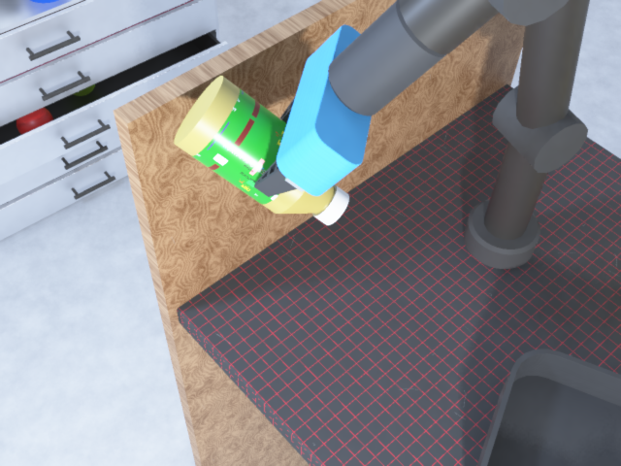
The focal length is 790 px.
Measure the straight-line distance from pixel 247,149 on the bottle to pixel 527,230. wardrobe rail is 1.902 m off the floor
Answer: 0.422 m
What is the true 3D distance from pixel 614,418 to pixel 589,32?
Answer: 1.997 m
